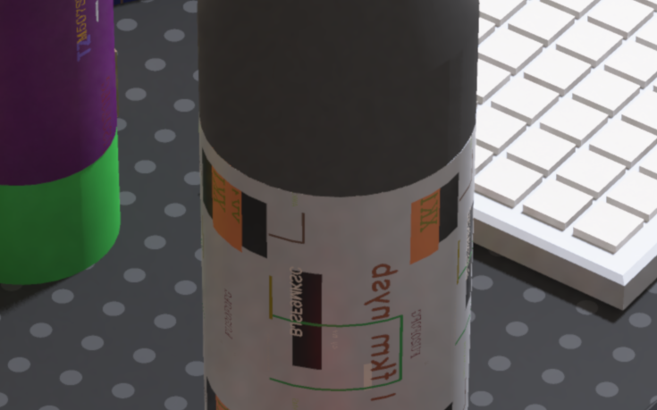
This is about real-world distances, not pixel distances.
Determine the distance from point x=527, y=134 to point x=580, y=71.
0.038 meters
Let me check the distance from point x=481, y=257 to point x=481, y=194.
0.02 meters
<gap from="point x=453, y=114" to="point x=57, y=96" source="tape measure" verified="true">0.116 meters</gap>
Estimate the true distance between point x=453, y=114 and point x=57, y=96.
0.116 meters
